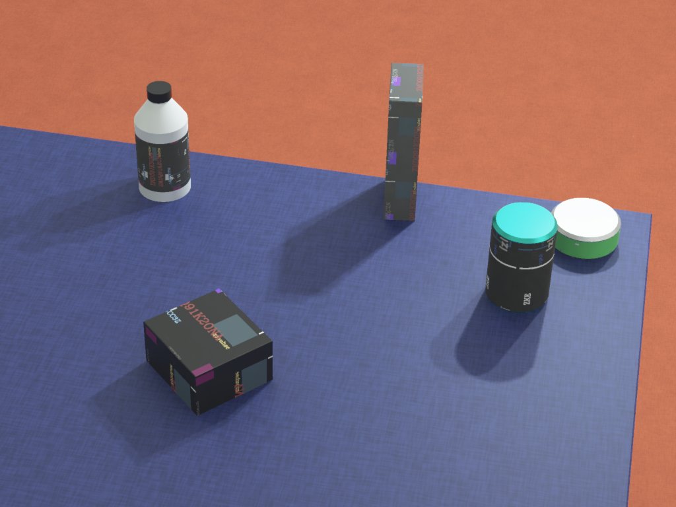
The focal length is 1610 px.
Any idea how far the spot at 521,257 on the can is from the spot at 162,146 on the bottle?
Approximately 47 centimetres.
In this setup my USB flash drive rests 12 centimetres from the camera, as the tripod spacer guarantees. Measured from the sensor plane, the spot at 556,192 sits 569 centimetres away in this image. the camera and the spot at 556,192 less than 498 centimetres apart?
Nope.
